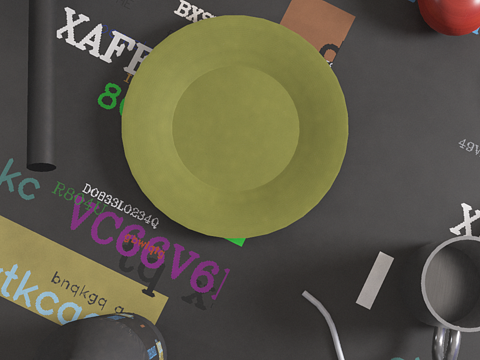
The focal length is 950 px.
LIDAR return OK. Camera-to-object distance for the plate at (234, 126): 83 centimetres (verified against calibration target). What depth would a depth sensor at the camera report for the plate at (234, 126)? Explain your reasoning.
Depth = 83.0 cm (as stated)
Answer: 83.0 cm
